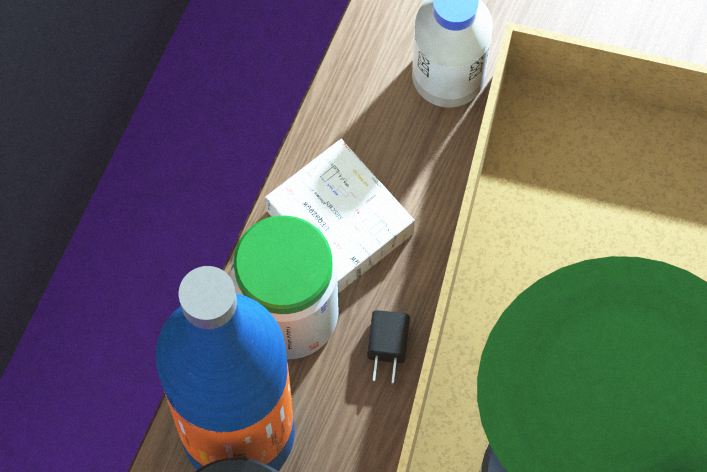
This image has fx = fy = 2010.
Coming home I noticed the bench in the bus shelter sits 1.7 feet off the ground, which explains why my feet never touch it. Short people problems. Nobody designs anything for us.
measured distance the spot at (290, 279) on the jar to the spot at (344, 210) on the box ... 0.4 feet.
